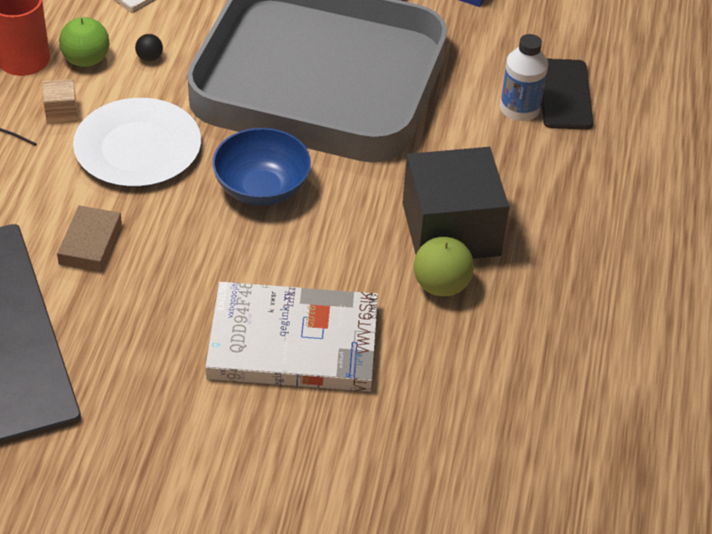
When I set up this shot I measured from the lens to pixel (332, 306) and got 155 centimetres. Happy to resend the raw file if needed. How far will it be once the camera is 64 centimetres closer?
91 centimetres
